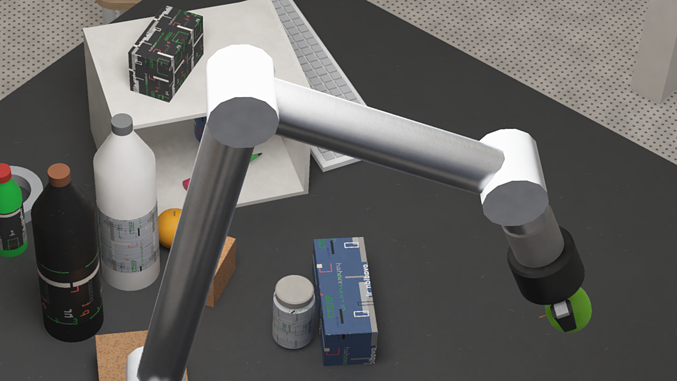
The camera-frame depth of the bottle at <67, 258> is 2.4 m.
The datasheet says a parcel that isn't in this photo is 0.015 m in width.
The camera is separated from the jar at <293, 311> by 2.5 m.
